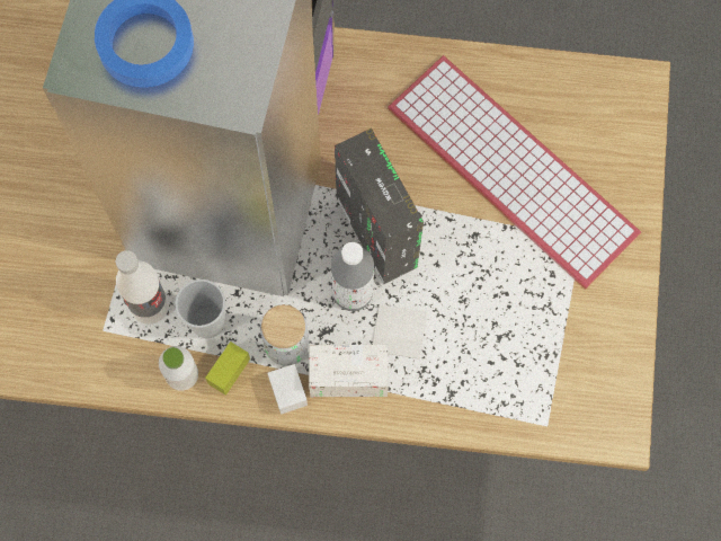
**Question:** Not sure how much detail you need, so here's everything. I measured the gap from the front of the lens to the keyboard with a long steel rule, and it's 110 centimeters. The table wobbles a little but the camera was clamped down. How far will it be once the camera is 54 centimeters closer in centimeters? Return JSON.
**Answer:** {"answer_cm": 56}

